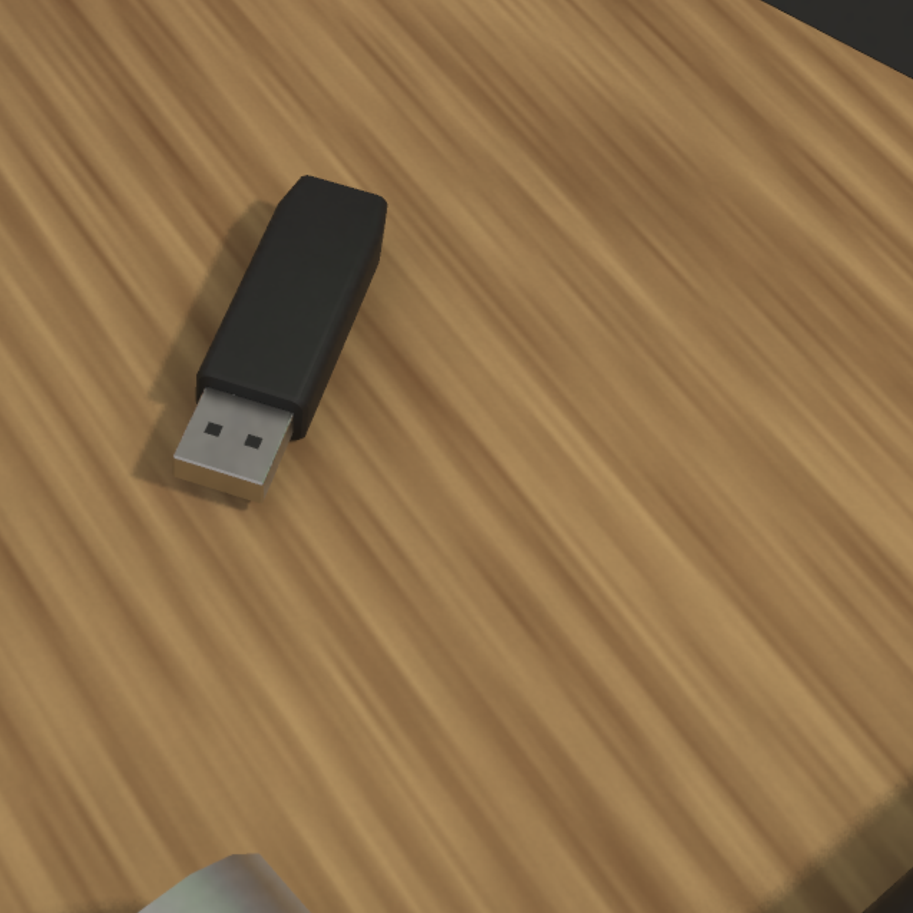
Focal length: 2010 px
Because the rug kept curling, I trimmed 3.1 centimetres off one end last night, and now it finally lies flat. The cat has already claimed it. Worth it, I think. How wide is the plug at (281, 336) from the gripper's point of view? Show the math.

Depth ≈ 25.9 cm
Opposite edges: (225, 314), (336, 361)
Span in pixels = sqrt((336 - 225)^2 + (361 - 314)^2) = 121 px
Real span = depth * span in pixels / focal length = 25.9 * 121 / 2010 = 1.6 cm
